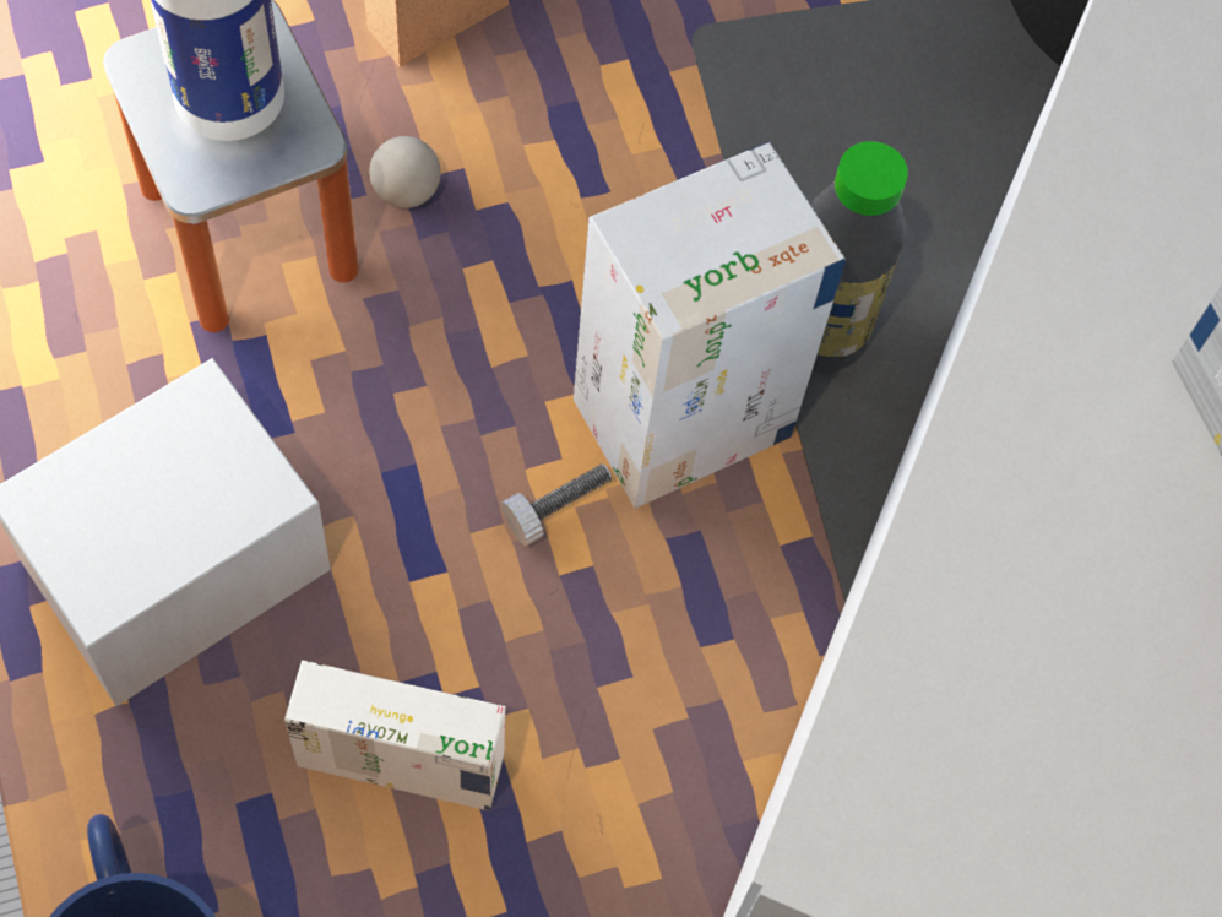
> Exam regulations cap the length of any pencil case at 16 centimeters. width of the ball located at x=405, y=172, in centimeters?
Maybe 3.5 centimeters.
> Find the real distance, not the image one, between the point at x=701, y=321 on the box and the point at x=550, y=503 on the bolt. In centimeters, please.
It comes to 16.5 centimeters.
